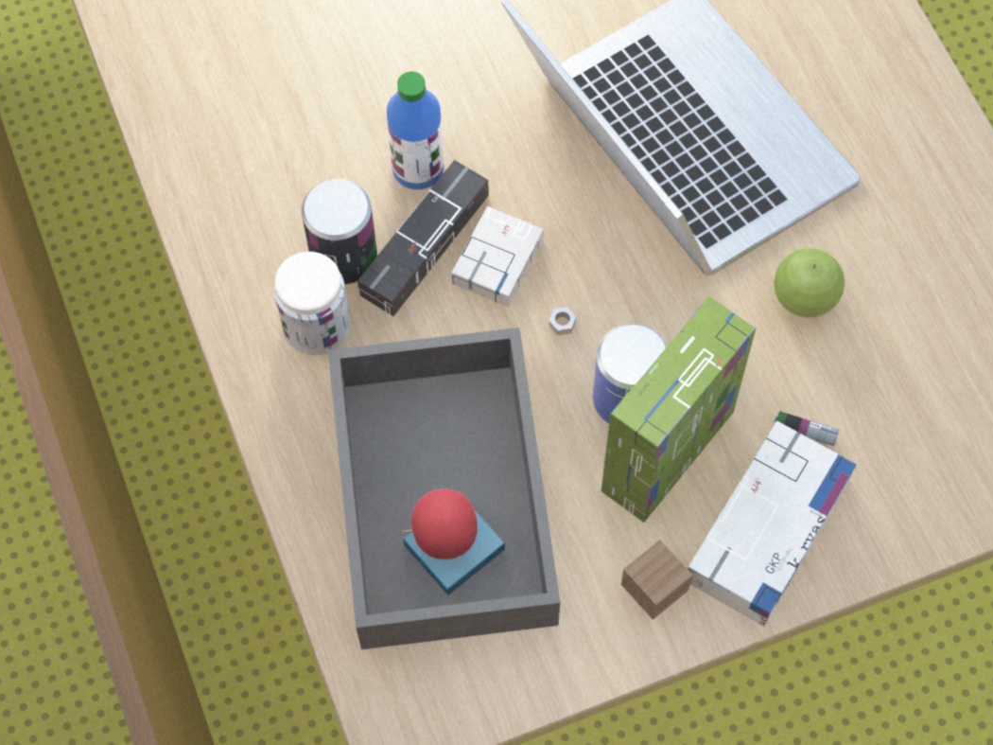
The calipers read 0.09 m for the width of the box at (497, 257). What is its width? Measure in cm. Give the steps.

Real size = 9.0 cm, as given
There's nothing to calculate: the width is 9.0 cm.
